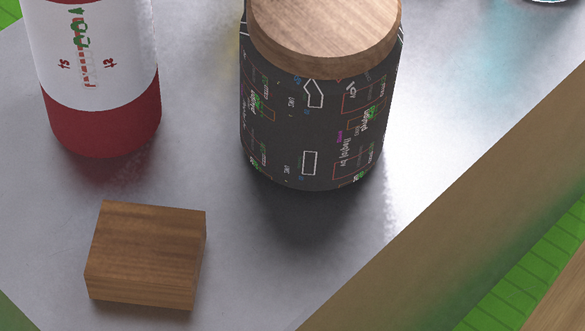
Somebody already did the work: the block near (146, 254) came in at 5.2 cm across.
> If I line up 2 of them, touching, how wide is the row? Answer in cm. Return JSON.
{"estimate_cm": 10.4}
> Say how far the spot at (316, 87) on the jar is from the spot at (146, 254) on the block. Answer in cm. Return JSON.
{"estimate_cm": 11.1}
